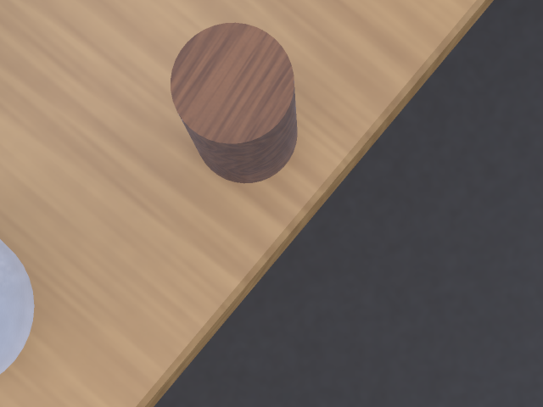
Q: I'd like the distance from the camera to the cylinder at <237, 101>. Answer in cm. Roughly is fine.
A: 32
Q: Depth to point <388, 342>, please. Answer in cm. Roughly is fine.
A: 117
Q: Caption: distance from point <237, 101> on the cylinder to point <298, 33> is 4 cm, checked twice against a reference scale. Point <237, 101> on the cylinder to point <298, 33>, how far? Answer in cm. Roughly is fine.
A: 4
